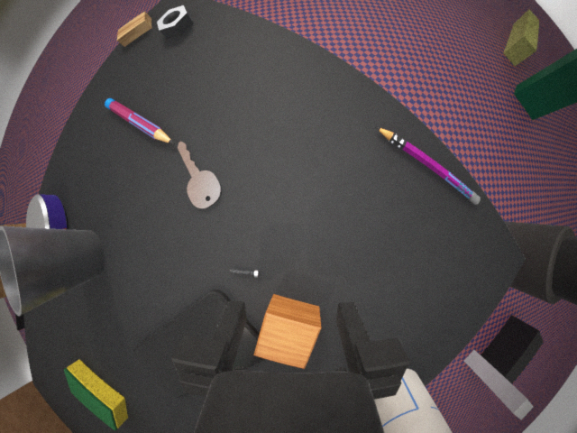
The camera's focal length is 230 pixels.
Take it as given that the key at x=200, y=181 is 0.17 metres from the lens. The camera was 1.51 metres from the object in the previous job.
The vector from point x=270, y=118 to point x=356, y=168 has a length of 0.08 metres.
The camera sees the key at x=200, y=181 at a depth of 0.17 metres.
